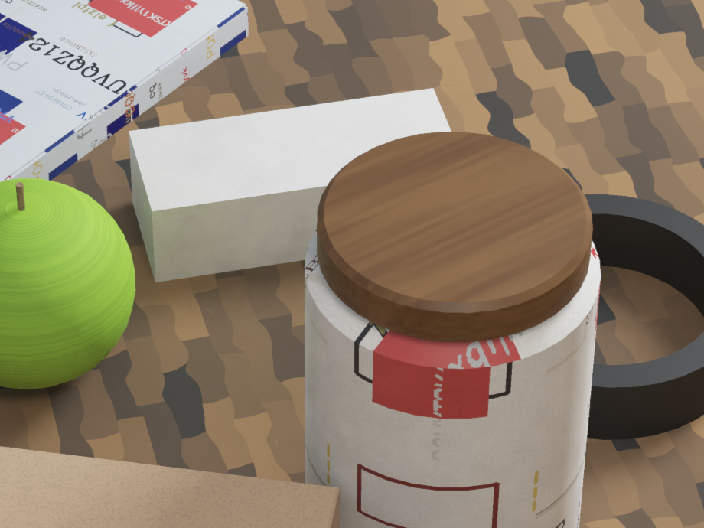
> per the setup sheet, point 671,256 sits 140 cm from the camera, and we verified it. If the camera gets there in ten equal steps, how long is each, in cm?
14 cm
